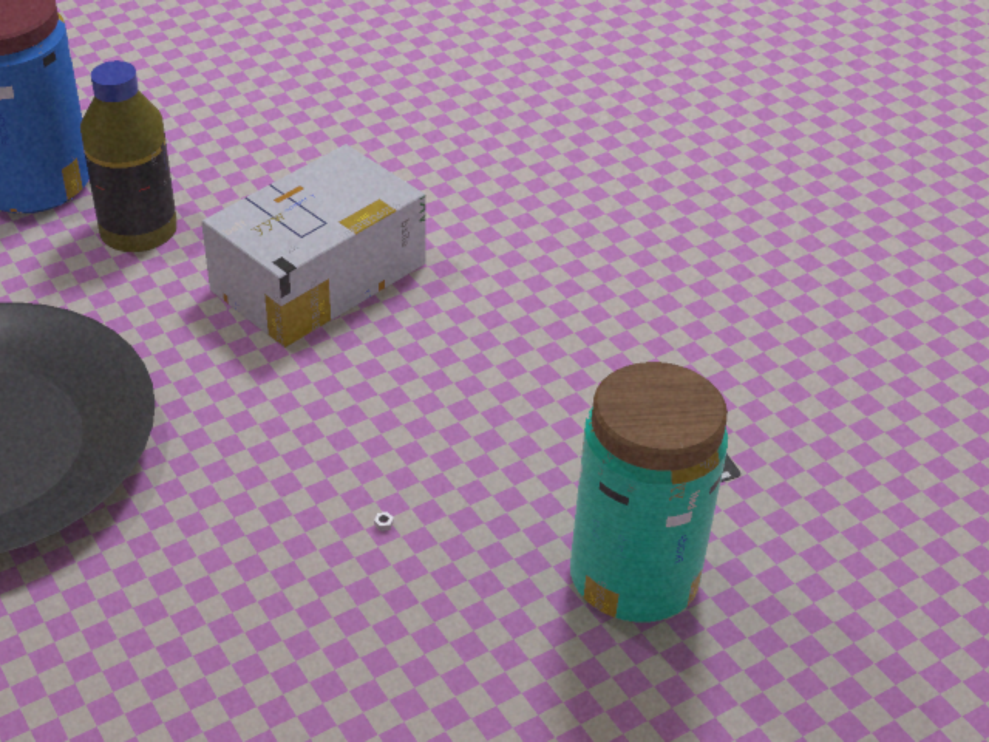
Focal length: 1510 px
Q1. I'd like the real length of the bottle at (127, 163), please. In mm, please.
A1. 134mm

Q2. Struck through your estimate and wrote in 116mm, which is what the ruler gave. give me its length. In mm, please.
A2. 116mm

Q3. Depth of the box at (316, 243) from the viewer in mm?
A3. 831mm

